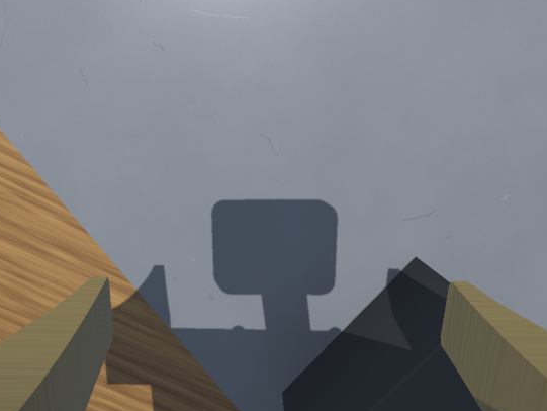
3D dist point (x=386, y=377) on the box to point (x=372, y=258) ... 47 mm.
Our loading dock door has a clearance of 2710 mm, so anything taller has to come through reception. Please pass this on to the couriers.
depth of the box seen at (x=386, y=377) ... 168 mm.
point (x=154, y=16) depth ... 165 mm.
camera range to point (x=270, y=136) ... 180 mm.
